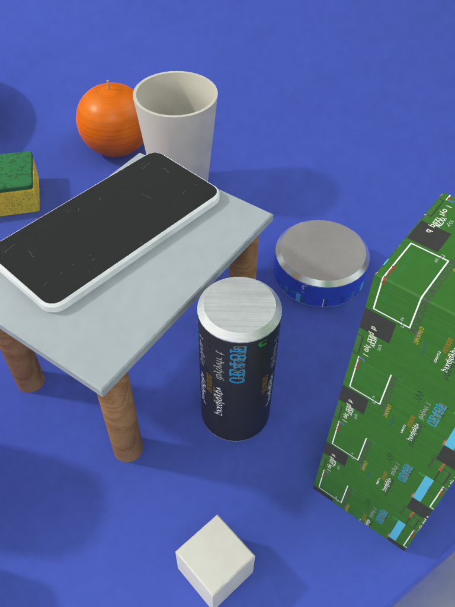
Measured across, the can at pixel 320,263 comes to 82 millimeters.
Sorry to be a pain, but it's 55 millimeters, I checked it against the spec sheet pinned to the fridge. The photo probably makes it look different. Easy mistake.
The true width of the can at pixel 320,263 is 55 millimeters.
